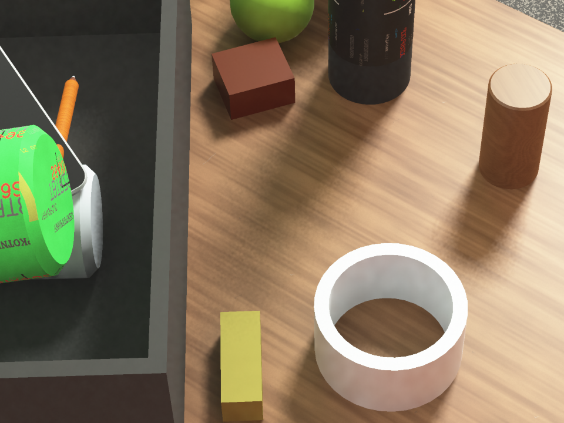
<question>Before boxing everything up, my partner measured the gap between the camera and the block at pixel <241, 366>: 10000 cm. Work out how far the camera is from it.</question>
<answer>It looks closer to 94.3 cm, so I'd double-check that 10000 cm.</answer>
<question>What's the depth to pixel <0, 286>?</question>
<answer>about 100.8 cm</answer>
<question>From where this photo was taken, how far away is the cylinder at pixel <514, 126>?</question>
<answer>about 99.8 cm</answer>
